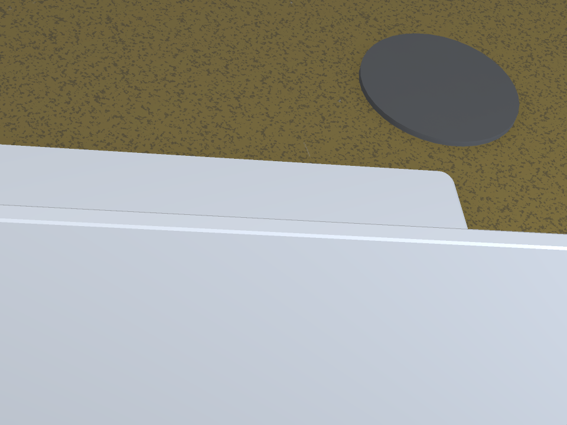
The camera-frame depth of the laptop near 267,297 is 0.689 m.
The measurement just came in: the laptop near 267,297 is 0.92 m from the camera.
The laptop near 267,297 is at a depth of 0.92 m.
